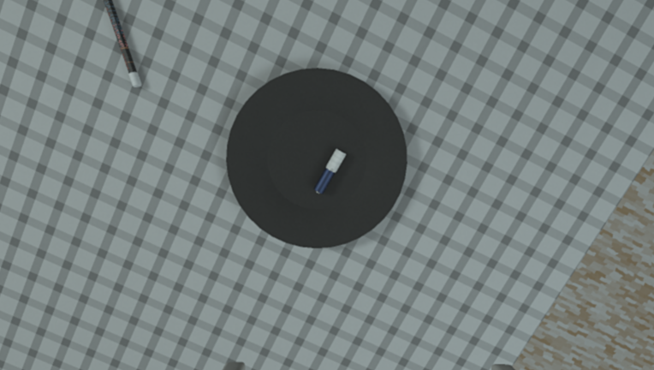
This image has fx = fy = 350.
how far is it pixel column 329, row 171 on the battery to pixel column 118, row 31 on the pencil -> 22.6 centimetres
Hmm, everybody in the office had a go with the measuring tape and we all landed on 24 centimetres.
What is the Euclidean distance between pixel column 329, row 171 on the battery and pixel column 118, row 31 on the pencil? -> 24 centimetres
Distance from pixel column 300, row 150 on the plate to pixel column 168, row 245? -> 17.5 centimetres
